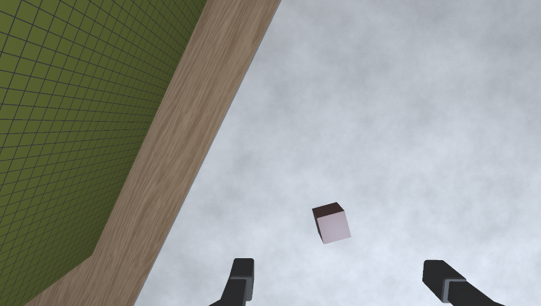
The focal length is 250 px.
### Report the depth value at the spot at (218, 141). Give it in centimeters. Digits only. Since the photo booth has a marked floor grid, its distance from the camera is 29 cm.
29

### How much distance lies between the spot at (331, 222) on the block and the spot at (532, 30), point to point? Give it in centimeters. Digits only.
31.3

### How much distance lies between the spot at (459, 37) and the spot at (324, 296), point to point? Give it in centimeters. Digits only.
34.5

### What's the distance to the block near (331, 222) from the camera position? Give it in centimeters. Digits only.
27

